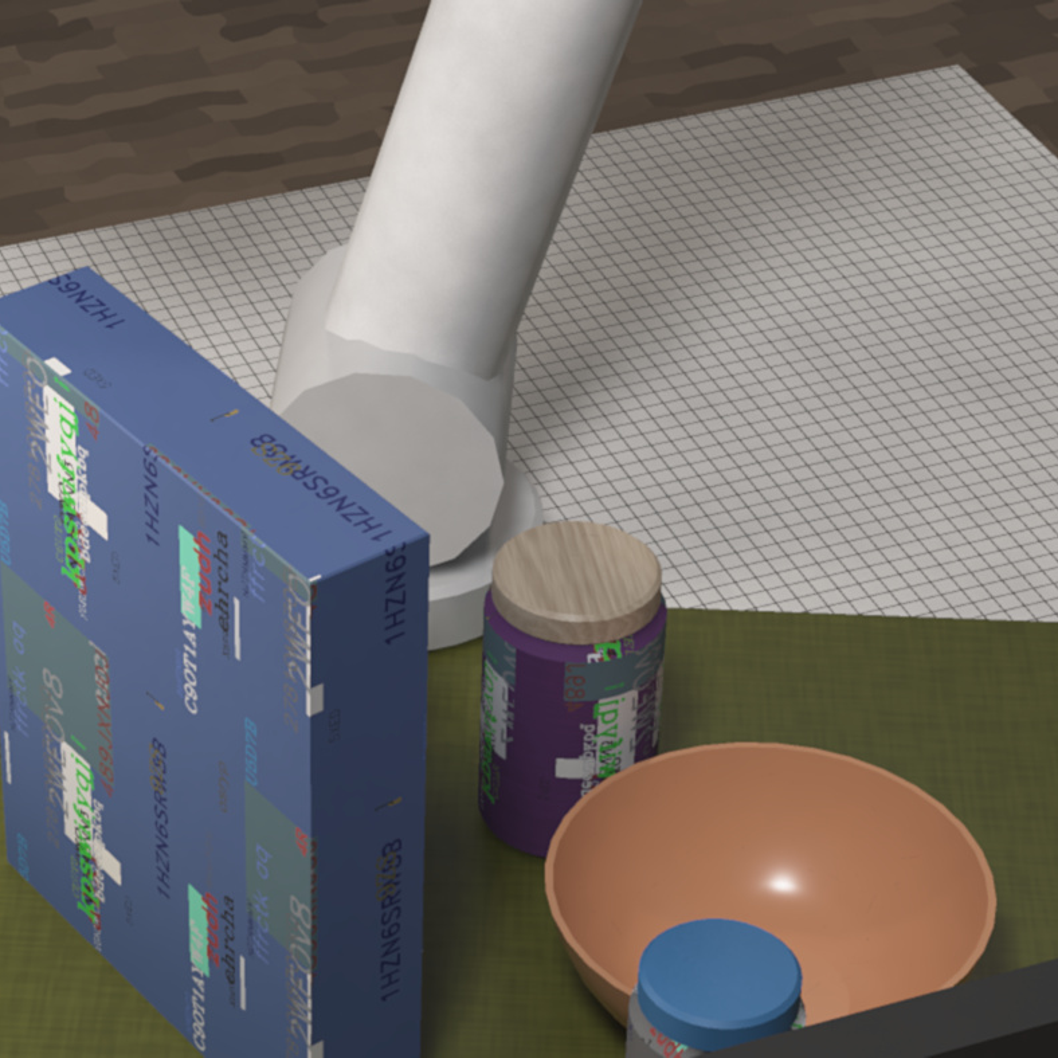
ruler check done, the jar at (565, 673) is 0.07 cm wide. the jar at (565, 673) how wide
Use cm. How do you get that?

0.07 cm can't be right, so I'll go by the picture.
Depth ~ 156.9 cm
Edge pixels: (481, 687), (660, 693)
Apparent size = sqrt((660 - 481)**2 + (693 - 687)**2) = 179 px
Focal length ~ 3900 px
Actual size = depth * apparent size / focal length = 156.9 * 179 / 3900 = 7.2 cm
